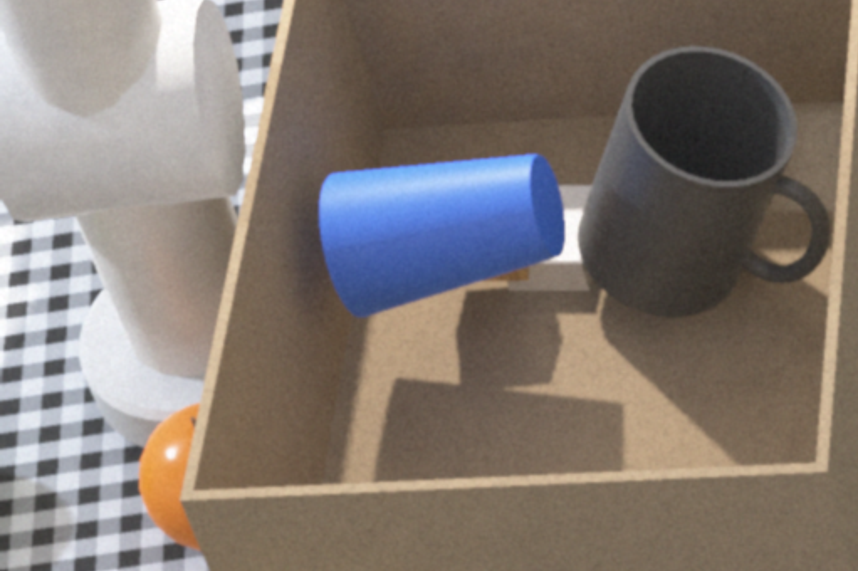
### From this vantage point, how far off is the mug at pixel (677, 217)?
approximately 2.01 metres

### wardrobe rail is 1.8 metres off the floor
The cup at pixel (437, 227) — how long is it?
approximately 0.12 metres

